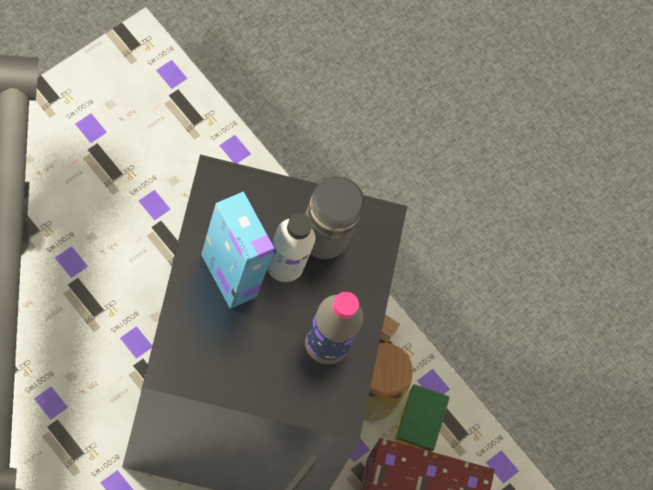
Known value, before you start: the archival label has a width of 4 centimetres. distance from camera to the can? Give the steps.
Actual size ≈ 6.4 cm
Edge pixels: (307, 207), (354, 228)
Apparent size = √((354 - 307)² + (228 - 207)²) = 51 px
Focal length ≈ 2050 px
Distance = focal length × actual size / apparent size = 2050 × 6.4 / 51 = 257.3 cm
